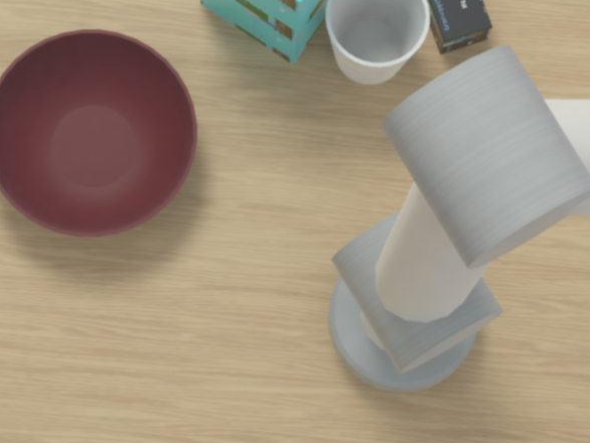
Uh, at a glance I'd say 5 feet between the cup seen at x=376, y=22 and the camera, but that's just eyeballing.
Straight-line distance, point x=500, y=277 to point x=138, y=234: 1 foot.
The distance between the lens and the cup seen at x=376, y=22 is 7 feet.
